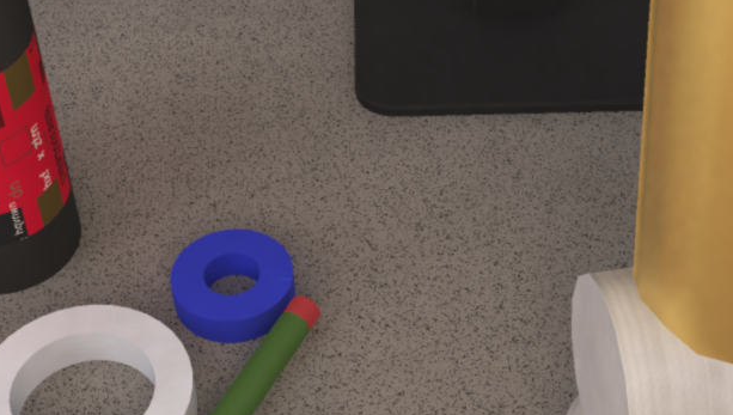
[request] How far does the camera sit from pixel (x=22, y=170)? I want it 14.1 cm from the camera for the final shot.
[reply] 78.2 cm
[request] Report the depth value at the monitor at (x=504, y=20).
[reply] 98.4 cm
